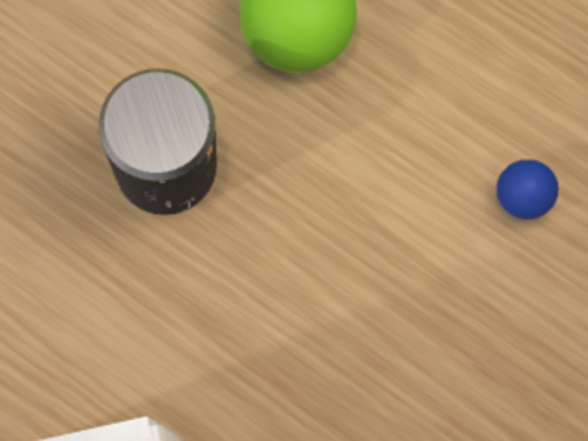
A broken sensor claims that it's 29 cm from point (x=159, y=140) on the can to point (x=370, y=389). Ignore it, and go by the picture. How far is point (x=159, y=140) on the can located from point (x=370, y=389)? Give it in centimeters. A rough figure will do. approx. 23 cm
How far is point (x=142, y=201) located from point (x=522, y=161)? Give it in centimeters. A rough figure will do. approx. 27 cm
